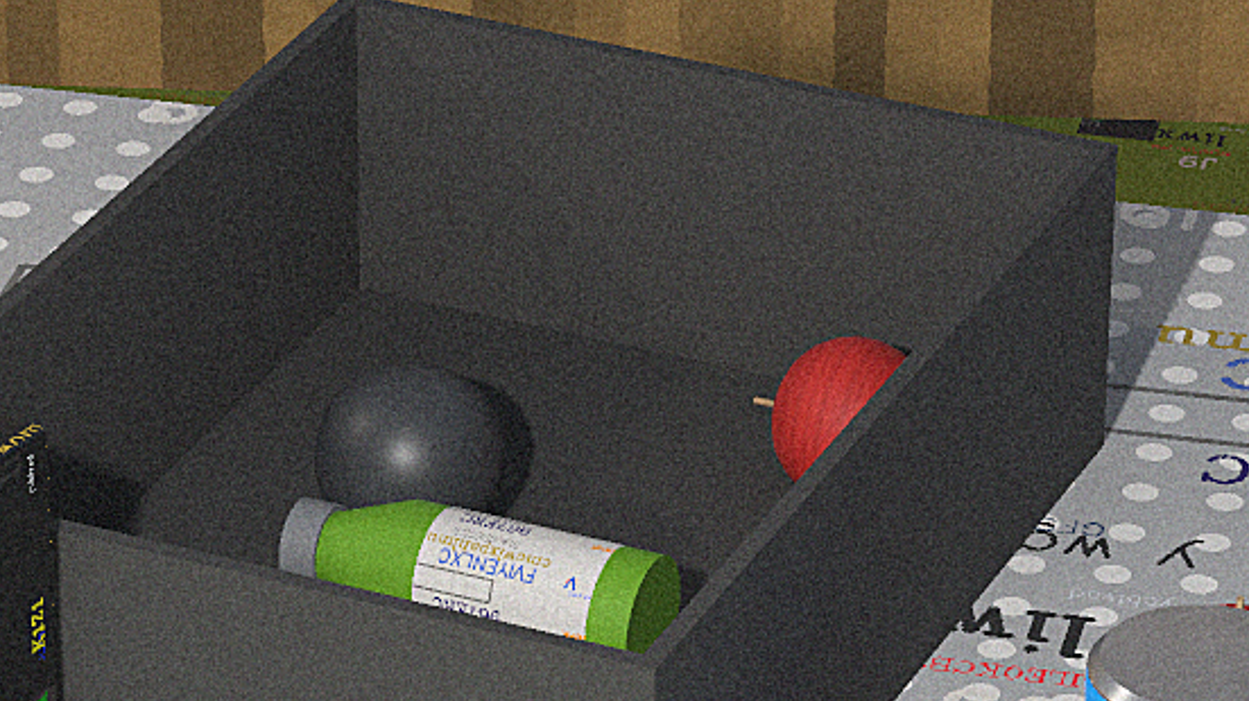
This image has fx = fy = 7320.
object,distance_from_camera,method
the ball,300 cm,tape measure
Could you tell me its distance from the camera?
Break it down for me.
Depth ≈ 300.0 cm (as stated)
No estimate is needed, so the answer is 300.0 cm.
